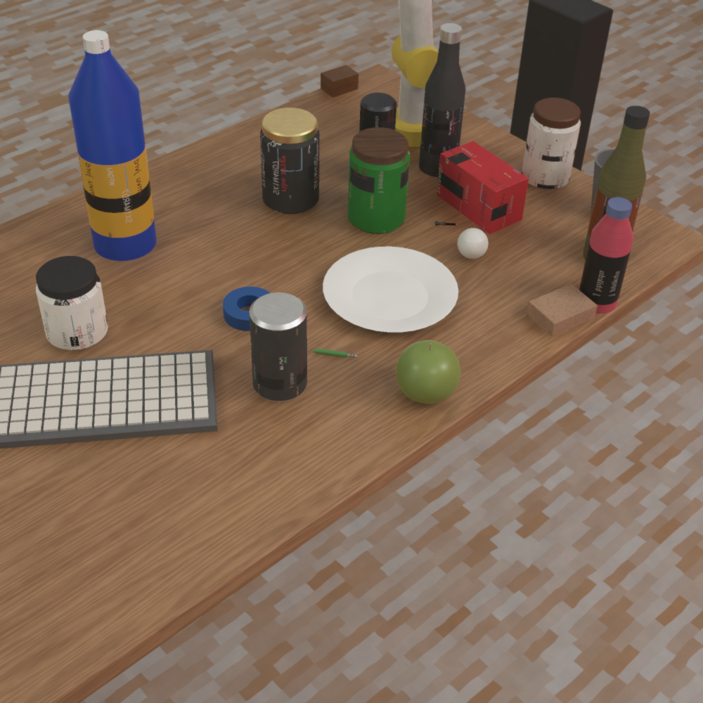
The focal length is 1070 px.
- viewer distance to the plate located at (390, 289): 144 cm
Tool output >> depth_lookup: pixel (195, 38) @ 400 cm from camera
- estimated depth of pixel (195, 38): 400 cm
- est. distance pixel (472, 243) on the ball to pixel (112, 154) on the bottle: 53 cm
